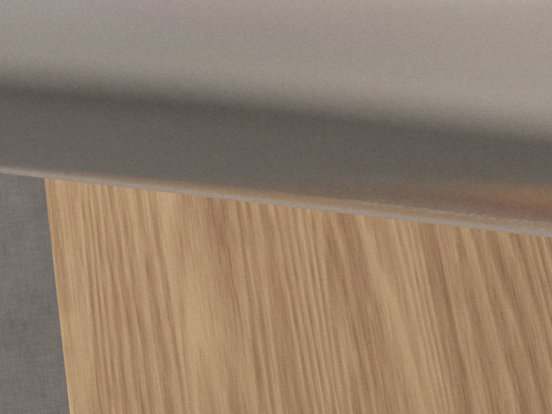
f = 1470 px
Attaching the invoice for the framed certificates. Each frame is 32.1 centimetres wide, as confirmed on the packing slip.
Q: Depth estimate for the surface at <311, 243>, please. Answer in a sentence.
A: I'd say 72.3 centimetres.
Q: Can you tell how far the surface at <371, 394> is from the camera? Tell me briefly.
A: 70 centimetres.
